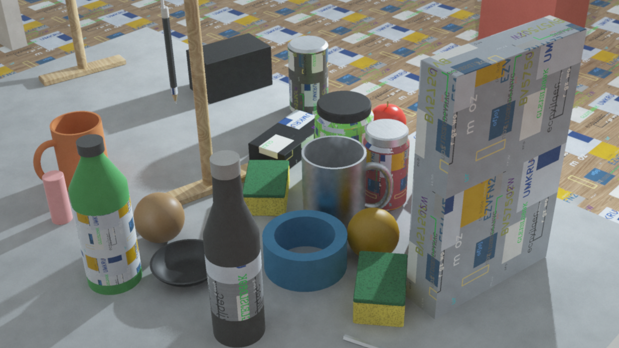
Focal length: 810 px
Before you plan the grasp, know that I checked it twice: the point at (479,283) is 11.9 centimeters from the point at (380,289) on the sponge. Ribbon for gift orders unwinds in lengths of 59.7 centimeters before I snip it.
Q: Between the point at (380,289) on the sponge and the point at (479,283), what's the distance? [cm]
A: 11.9 centimeters.
